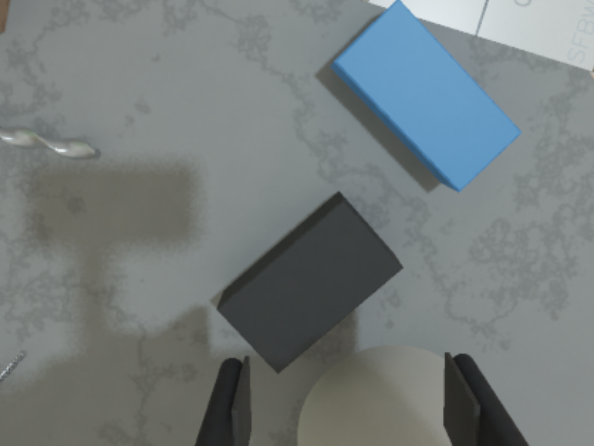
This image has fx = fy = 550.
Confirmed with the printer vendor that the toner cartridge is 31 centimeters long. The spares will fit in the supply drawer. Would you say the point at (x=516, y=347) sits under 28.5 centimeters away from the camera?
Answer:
yes
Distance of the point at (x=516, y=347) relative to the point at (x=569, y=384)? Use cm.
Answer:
3.1 centimeters
